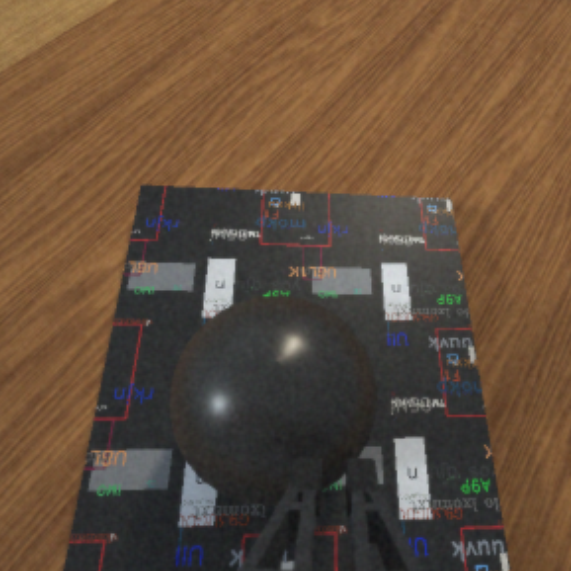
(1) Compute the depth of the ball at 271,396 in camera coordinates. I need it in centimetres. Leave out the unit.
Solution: 12.2
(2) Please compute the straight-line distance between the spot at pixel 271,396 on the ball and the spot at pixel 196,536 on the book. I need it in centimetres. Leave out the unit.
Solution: 7.9
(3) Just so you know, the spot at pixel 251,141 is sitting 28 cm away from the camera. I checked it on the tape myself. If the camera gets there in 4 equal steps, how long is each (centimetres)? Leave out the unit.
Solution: 7
